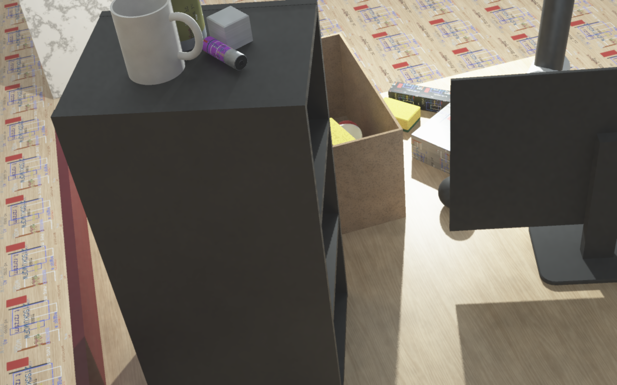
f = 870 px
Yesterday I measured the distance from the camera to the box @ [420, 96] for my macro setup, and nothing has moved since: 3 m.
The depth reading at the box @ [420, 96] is 3 m.
